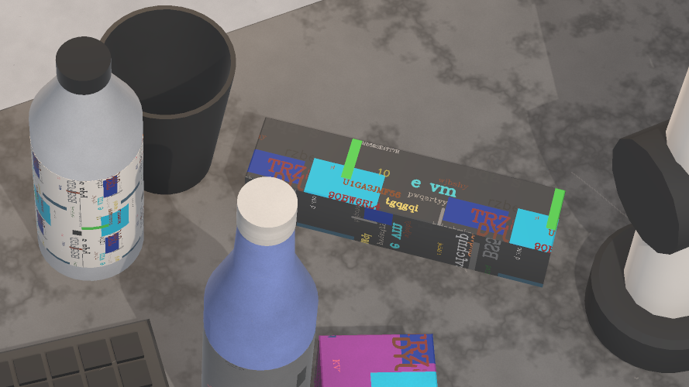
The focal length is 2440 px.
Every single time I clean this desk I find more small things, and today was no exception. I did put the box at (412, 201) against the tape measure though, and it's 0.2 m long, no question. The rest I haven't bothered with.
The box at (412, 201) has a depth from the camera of 1.6 m.
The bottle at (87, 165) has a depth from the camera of 1.5 m.
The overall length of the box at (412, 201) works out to 0.2 m.
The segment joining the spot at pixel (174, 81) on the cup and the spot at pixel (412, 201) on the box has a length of 0.2 m.
